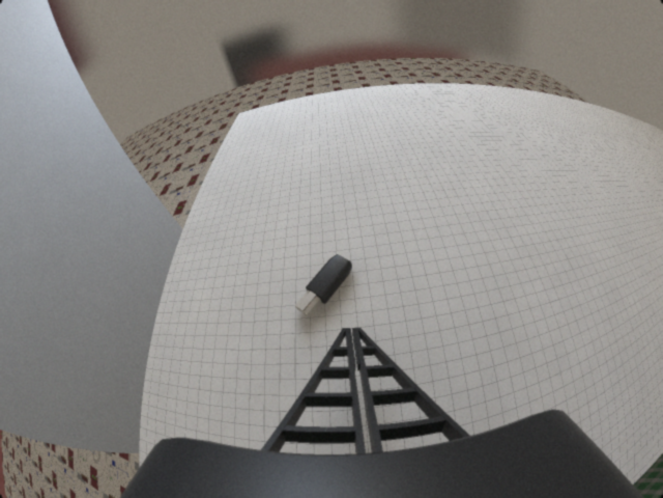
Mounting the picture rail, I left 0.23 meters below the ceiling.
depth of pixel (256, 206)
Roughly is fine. About 0.26 meters
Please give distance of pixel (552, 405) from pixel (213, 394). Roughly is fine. About 0.24 meters
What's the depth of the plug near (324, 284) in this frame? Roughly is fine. About 0.18 meters
